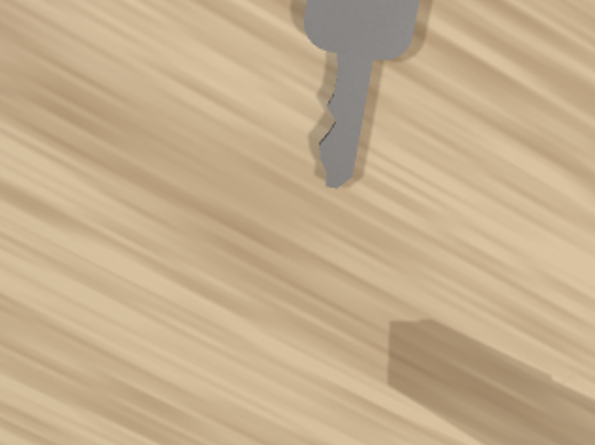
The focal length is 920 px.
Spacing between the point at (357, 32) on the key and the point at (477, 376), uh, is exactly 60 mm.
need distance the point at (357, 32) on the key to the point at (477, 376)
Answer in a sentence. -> That's given as 60 mm.
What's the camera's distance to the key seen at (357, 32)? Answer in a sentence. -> The depth is 126 mm.
